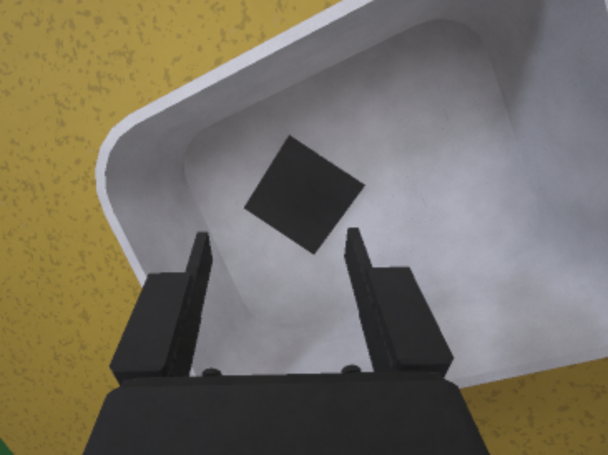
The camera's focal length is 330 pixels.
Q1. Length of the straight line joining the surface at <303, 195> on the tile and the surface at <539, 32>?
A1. Approx. 147 mm.

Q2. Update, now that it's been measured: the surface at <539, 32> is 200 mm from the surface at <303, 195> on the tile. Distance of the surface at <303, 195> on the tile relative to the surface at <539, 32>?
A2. 200 mm.

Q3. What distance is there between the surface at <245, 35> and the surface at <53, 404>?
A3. Approx. 523 mm.

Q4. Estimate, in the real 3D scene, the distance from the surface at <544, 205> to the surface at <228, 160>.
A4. Approx. 277 mm.

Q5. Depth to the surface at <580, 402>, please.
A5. Approx. 355 mm.

